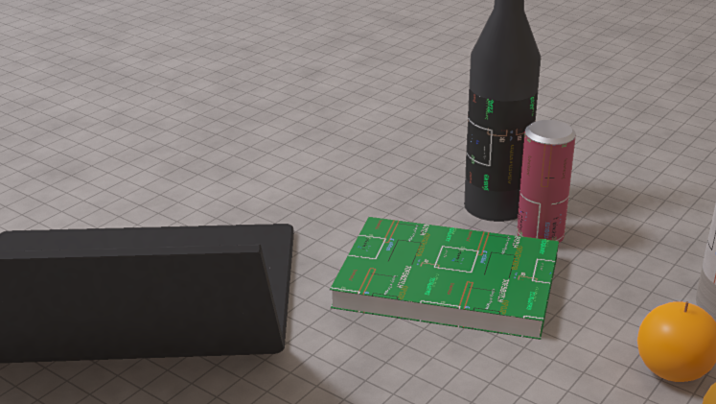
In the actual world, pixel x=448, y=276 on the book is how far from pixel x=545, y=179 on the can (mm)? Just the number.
150

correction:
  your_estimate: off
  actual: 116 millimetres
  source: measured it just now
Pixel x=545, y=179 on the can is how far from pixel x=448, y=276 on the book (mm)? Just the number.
116

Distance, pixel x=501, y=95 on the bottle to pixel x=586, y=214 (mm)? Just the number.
149

